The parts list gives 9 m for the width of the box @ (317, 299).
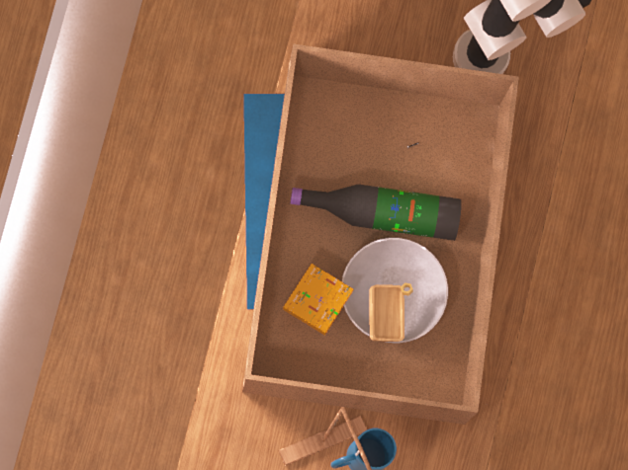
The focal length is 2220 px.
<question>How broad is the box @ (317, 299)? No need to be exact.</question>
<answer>9 m can't be right. It looks like about 9 cm.</answer>
